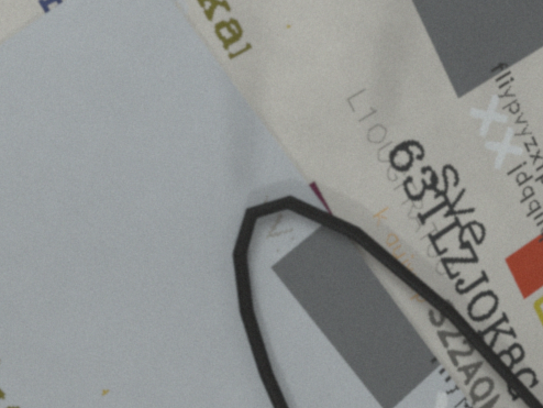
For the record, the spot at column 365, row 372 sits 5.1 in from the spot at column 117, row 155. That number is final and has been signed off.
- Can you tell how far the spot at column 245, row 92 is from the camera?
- 7.7 in.
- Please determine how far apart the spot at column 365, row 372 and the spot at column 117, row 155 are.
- 5.1 in.
